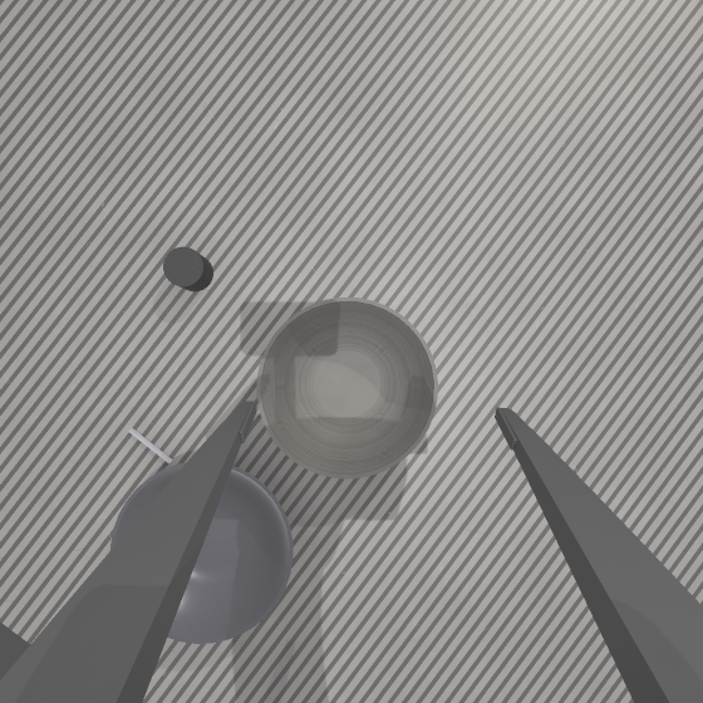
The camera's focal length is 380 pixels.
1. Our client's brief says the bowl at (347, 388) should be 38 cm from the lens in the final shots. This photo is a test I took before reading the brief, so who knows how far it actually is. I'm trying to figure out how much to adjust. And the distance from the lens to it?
33.4 cm
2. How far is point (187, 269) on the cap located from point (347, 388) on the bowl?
16.5 cm
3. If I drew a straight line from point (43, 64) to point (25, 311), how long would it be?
21.8 cm
